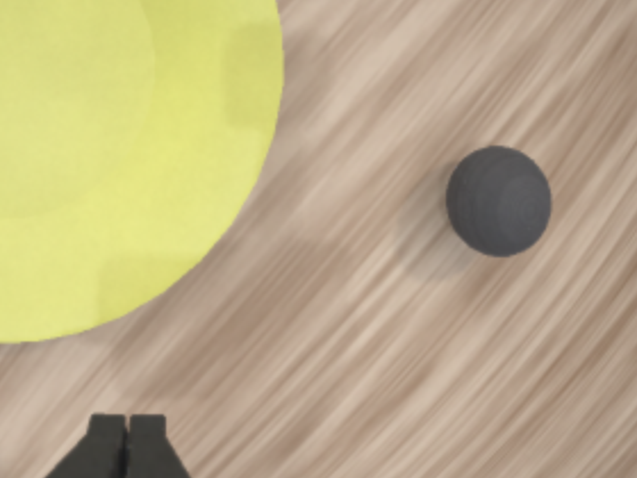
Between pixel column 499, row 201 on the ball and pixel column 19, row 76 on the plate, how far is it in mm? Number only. 161
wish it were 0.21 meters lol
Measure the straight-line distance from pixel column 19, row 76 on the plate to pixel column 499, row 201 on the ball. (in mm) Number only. 161
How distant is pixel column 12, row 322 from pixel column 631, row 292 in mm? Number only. 278
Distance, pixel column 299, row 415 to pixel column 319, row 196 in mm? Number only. 87
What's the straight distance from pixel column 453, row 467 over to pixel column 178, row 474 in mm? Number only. 193
